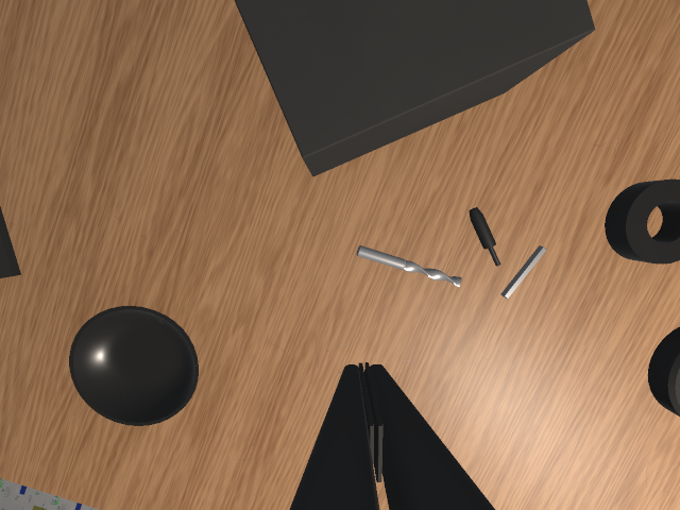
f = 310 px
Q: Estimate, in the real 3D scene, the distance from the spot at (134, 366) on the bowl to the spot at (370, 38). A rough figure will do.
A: That's roughly 30 cm.
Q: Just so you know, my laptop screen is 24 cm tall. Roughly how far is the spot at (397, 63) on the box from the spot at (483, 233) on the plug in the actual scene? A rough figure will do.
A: About 15 cm.
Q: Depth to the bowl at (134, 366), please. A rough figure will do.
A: Around 26 cm.
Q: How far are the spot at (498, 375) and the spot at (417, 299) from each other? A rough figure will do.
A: Just about 10 cm.
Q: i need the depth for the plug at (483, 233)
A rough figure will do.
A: Its depth is about 25 cm.
